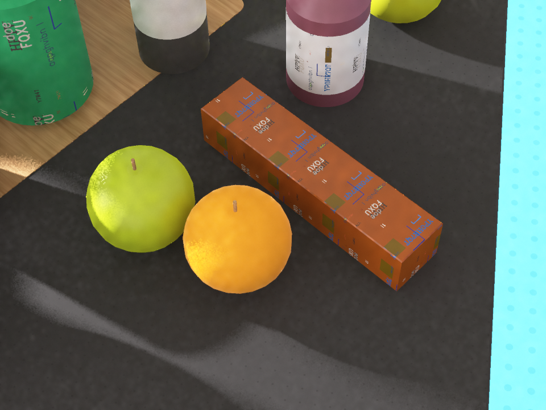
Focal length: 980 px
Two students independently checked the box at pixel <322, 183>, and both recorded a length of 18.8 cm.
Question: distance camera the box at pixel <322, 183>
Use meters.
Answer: 0.653

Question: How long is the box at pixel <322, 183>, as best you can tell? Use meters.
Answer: 0.188

